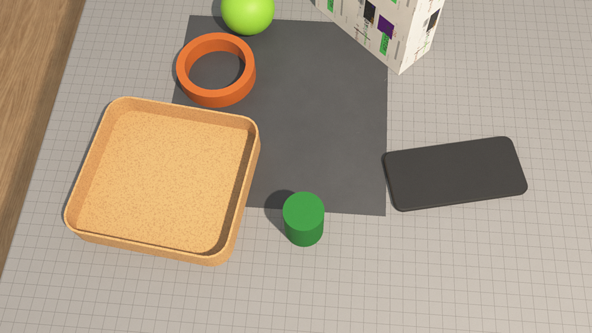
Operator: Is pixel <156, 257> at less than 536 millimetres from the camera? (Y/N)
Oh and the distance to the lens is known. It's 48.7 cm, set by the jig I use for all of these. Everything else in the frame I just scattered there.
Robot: Y.
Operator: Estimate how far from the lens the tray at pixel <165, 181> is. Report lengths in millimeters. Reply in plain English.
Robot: The camera is 515 millimetres from the tray at pixel <165, 181>.
